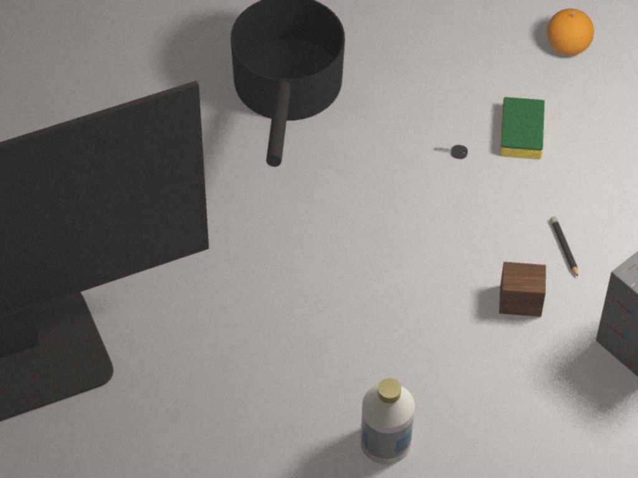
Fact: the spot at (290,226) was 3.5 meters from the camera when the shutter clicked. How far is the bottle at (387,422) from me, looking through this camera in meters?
3.12
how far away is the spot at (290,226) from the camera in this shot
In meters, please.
3.5
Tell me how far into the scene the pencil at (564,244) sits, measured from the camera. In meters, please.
3.47
